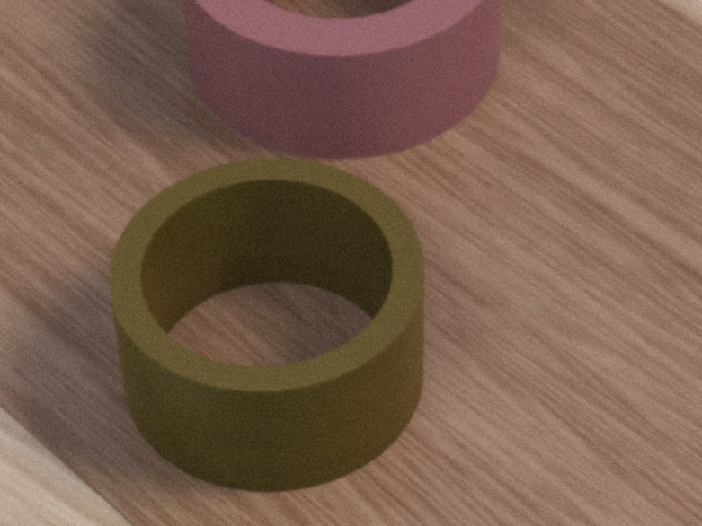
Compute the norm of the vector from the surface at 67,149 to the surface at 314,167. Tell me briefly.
Straight line: 116 millimetres.

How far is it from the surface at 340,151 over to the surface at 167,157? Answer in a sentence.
They're about 60 millimetres apart.

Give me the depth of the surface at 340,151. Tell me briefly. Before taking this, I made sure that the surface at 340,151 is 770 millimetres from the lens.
Depth: 770 millimetres.

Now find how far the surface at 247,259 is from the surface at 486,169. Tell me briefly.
Straight line: 96 millimetres.

